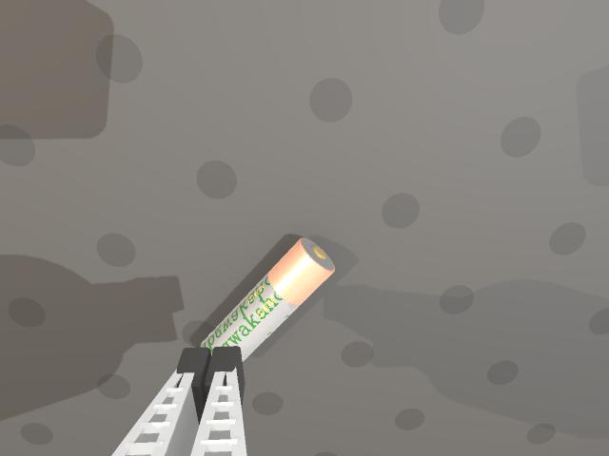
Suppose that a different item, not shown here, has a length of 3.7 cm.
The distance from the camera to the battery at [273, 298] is 16.1 cm.
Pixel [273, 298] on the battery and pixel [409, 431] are 11.7 cm apart.
